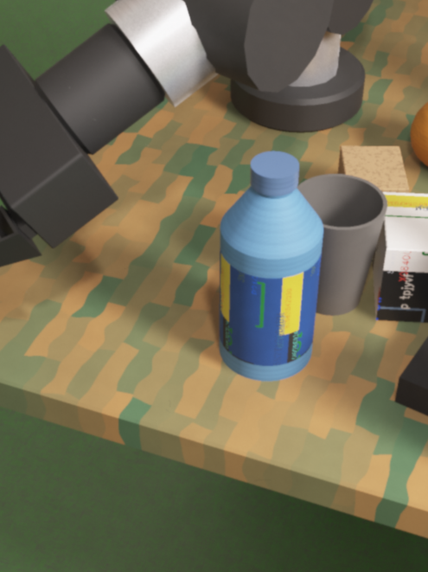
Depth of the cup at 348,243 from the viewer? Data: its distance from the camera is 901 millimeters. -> 901 millimeters
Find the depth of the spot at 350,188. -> 955 millimeters
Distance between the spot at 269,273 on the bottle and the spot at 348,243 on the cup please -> 111 millimeters
